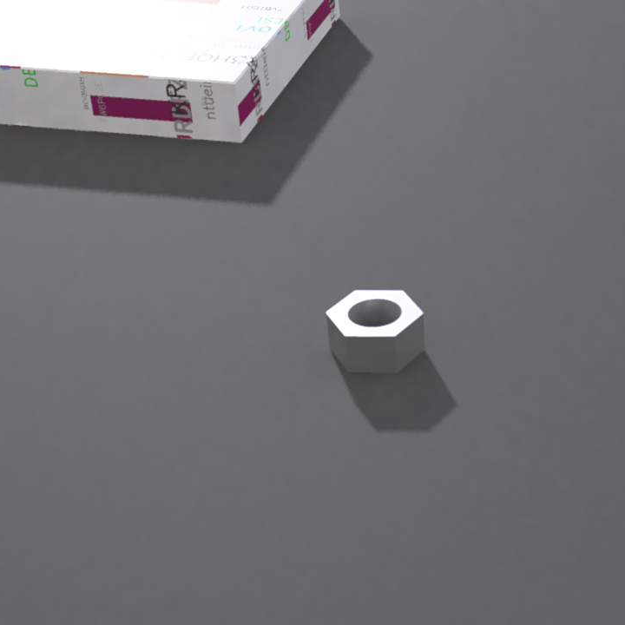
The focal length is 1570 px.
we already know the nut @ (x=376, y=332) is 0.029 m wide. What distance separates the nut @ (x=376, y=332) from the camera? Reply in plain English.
0.471 m.
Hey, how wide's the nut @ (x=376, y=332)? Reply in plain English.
It's 0.029 m, as stated.
